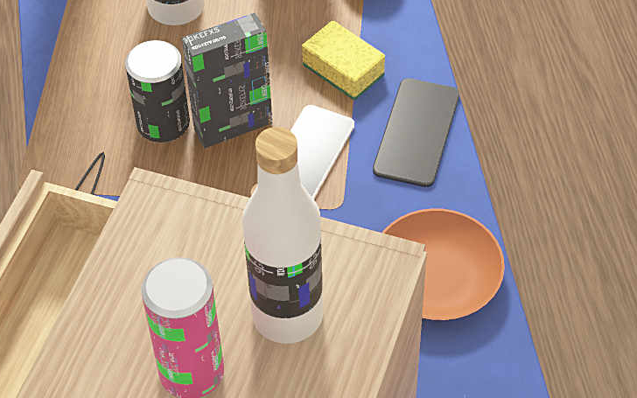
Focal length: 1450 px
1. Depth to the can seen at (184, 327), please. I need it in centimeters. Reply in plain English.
Along the camera's viewing axis, the can seen at (184, 327) is 107.9 cm out.
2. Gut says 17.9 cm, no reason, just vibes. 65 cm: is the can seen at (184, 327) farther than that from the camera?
Yes
